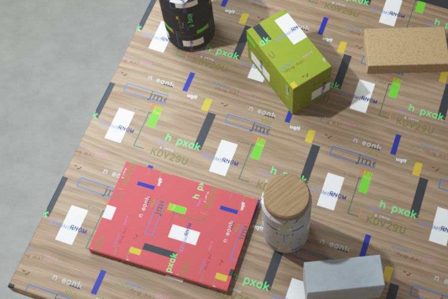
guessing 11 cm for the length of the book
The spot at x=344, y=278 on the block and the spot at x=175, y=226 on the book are 25.2 cm apart.
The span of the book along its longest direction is 20.2 cm.
